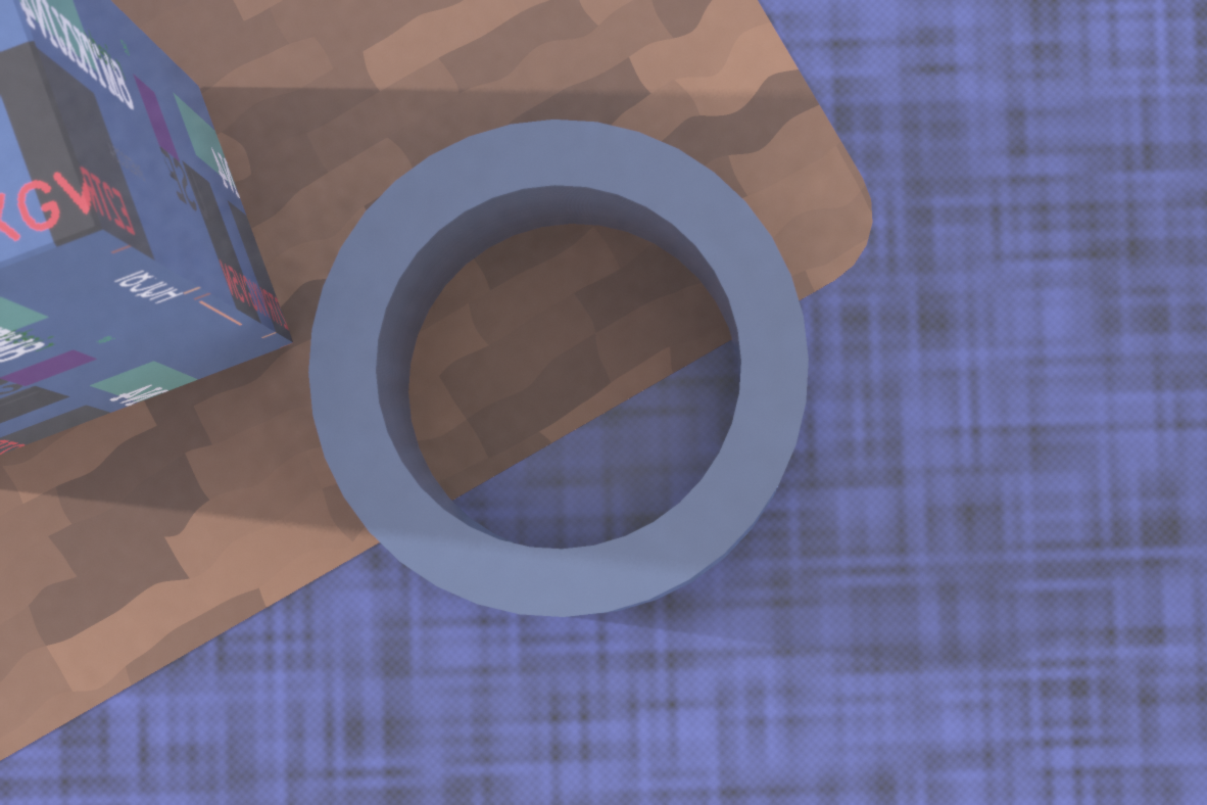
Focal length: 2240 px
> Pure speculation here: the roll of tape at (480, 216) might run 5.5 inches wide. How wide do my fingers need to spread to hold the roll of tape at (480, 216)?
4.1 inches
